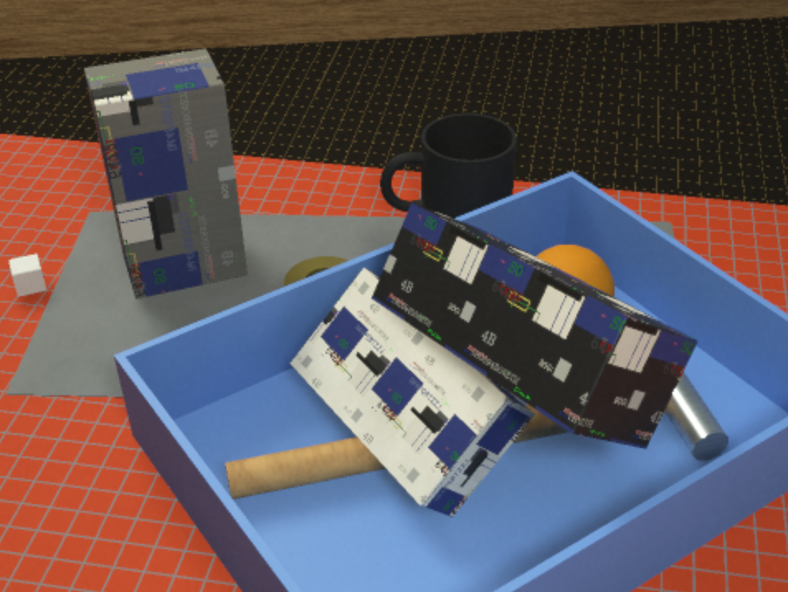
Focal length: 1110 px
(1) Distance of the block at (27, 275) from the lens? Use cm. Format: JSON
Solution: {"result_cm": 89.5}
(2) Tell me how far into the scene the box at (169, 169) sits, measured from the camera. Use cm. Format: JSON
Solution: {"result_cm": 84}
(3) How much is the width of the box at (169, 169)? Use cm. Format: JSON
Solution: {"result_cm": 9.4}
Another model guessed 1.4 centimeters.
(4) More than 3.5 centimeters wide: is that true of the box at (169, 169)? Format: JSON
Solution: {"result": true}
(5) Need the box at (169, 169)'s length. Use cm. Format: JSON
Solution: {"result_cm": 18.4}
